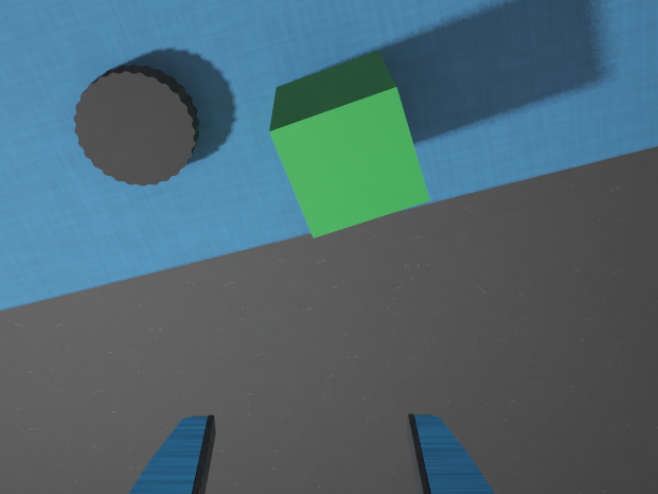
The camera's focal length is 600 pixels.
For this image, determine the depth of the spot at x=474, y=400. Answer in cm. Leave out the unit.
159

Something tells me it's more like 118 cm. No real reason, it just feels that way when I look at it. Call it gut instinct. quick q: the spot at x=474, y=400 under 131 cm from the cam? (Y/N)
N

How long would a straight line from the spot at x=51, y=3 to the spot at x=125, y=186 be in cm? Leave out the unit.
8

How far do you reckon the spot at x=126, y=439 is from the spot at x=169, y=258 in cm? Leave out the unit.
151

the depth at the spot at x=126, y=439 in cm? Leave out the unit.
162

